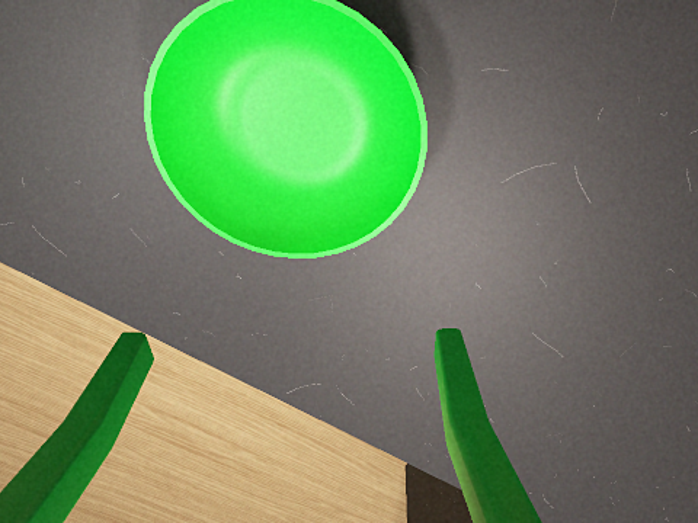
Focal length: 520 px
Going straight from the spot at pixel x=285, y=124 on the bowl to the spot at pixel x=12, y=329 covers 164.4 centimetres.
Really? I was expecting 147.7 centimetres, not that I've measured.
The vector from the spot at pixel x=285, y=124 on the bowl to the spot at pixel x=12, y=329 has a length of 164.4 centimetres.
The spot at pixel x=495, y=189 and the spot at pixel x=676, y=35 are 11.3 centimetres apart.
